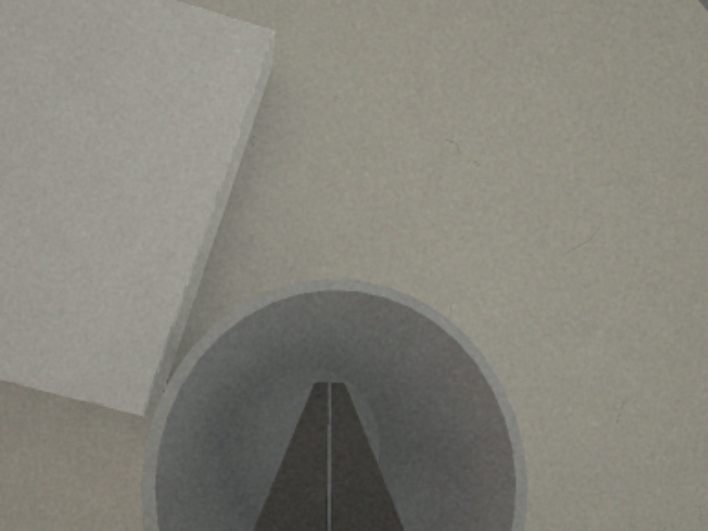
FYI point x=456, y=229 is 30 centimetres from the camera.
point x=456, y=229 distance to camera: 30 centimetres
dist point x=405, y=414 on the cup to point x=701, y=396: 19.9 centimetres
